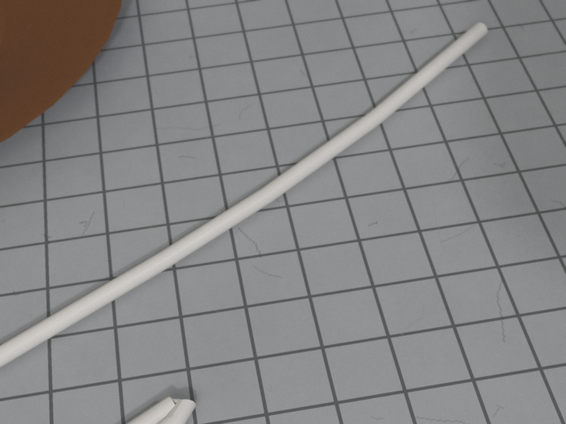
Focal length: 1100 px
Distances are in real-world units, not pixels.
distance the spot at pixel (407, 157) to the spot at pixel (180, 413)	119 mm
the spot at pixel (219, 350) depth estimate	300 mm
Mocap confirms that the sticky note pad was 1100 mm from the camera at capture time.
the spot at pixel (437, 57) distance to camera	378 mm
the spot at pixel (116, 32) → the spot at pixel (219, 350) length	153 mm
